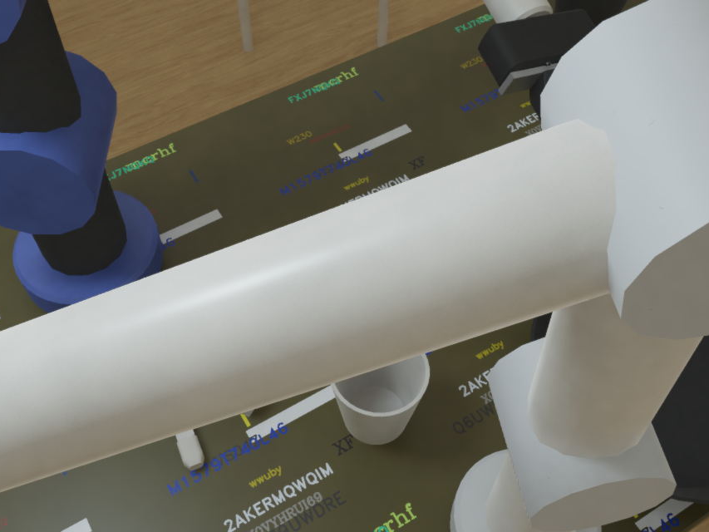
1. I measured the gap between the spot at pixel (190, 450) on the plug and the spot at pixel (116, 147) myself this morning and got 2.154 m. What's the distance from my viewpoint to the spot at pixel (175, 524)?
0.86 m.
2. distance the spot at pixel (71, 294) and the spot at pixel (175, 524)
0.294 m.
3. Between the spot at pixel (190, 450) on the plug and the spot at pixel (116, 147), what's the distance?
2.154 m.
